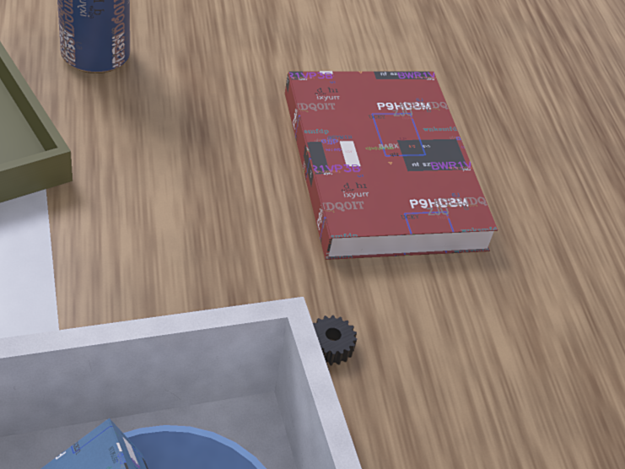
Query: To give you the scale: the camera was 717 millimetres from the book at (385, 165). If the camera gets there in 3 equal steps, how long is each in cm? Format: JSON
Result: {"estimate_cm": 23.9}
